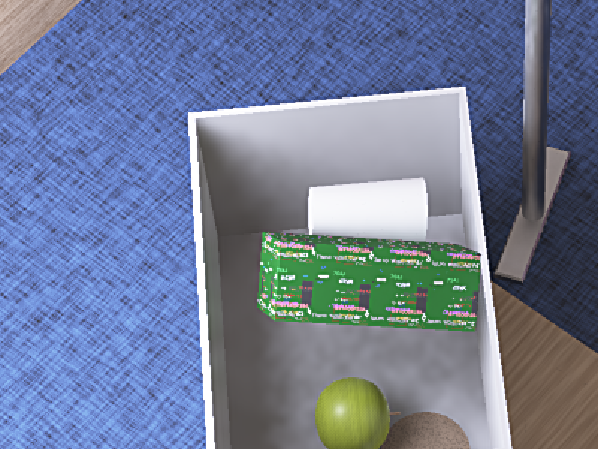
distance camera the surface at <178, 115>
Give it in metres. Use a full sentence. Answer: Seen from the camera, the surface at <178, 115> lies at a depth of 2.55 meters.
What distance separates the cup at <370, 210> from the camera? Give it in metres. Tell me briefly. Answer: The depth at the cup at <370, 210> is 2.26 meters.
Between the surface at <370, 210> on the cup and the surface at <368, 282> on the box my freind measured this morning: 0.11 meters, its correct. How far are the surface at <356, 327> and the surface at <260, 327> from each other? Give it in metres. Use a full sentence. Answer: The distance from the surface at <356, 327> to the surface at <260, 327> is 0.09 meters.
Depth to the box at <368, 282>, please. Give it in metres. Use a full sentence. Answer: The distance between the lens and the box at <368, 282> is 2.16 meters.
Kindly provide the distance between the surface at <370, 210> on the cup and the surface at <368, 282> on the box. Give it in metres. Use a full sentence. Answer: A straight line from the surface at <370, 210> on the cup to the surface at <368, 282> on the box would be 0.11 meters long.
